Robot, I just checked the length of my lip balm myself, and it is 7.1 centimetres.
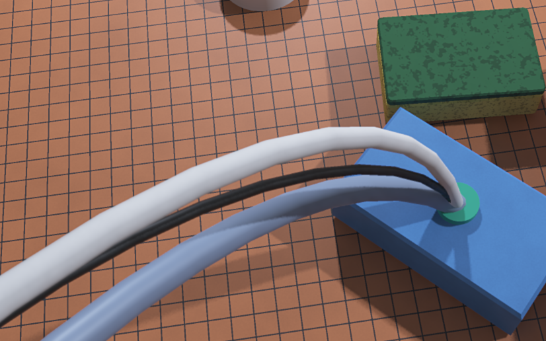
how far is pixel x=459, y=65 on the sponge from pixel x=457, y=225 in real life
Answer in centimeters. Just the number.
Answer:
11.1
